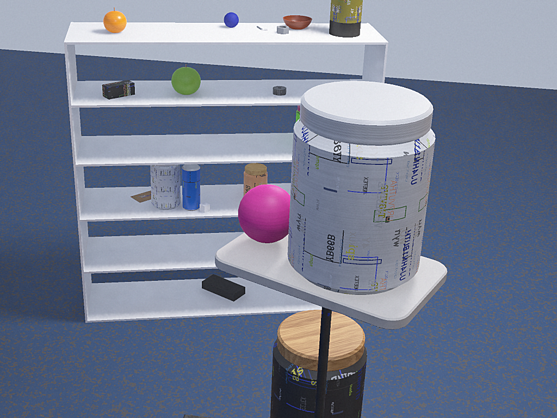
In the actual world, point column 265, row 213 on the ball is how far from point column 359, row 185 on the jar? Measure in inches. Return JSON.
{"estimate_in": 3.6}
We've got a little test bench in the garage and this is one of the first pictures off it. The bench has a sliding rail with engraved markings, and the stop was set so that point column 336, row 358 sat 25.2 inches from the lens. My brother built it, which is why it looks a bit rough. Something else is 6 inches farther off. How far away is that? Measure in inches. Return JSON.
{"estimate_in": 31.2}
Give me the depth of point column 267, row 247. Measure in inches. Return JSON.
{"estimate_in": 20.1}
